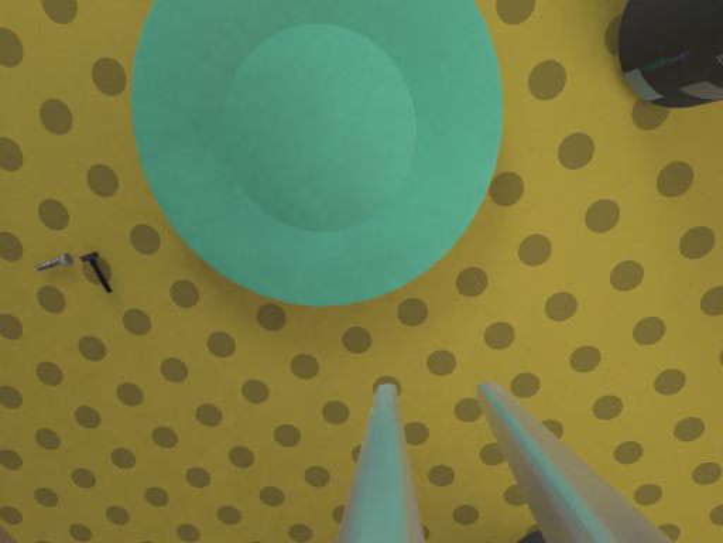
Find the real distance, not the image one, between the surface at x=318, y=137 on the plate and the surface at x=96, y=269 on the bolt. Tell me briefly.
Approximately 6.5 in.

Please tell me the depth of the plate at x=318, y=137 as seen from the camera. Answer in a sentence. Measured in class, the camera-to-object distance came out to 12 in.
It's 12 in.

